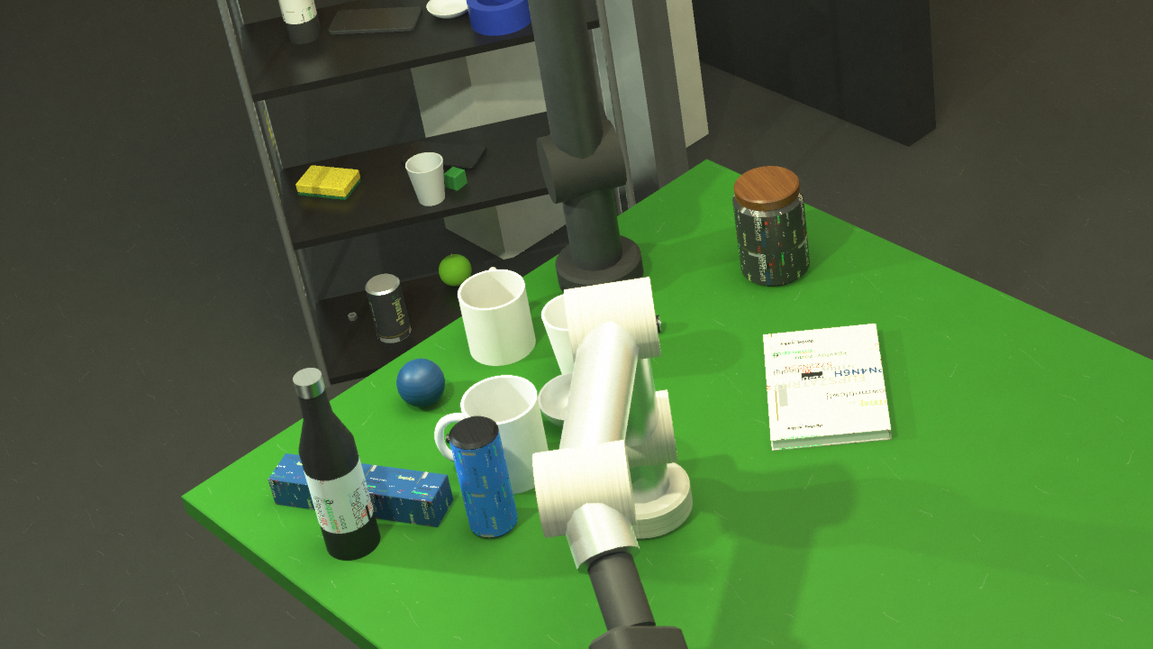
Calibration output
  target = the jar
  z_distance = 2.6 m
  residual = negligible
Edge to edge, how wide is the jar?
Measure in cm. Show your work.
Depth ~ 260.0 cm (your figure)
Edges: (736, 229), (805, 222)
Span in the image = sqrt((805 - 736)**2 + (229 - 222)**2) = 69 px
Focal length ~ 2150 px
Physical span = depth * span in the image / focal length = 260.0 * 69 / 2150 = 8.3 cm
